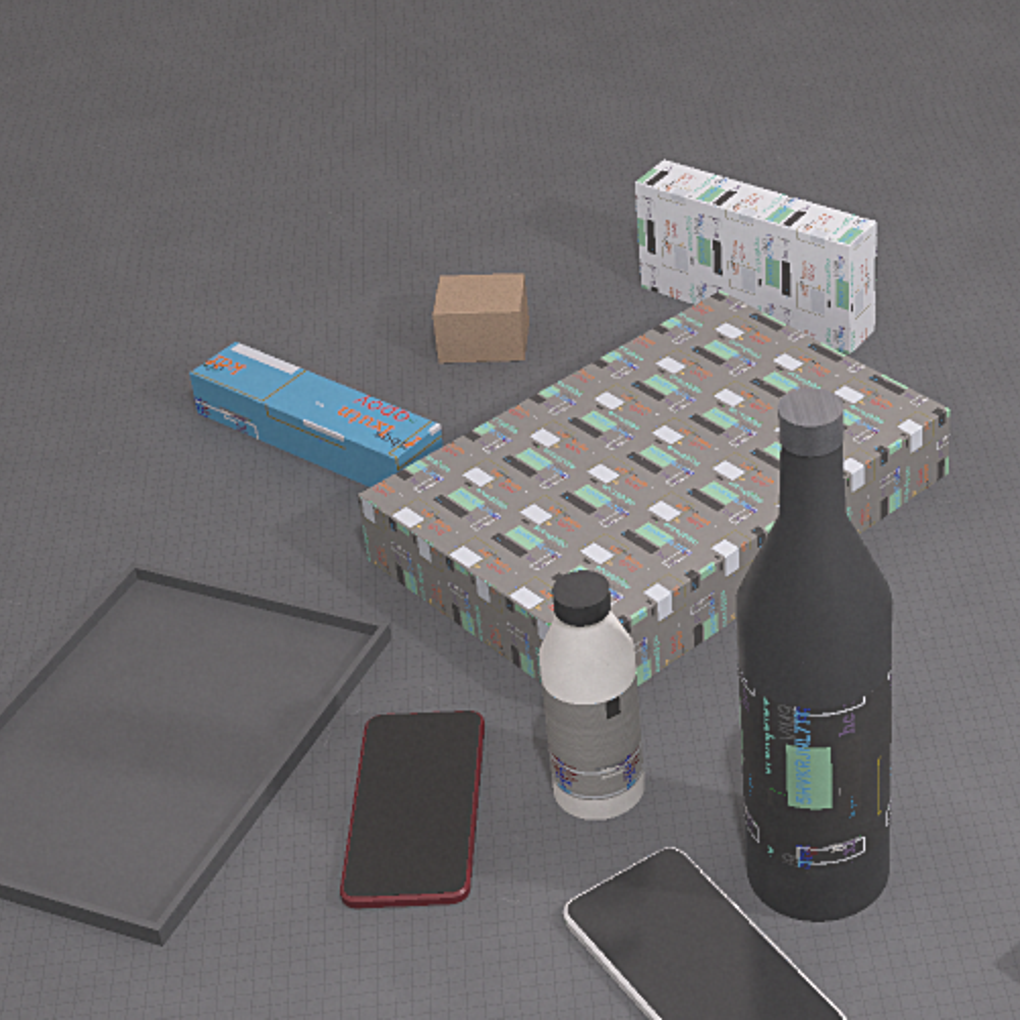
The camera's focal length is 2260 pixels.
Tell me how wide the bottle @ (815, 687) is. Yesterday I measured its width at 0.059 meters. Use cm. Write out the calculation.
Actual span ≈ 5.9 cm (as stated)
No estimate is needed, so the answer is 5.9 cm.
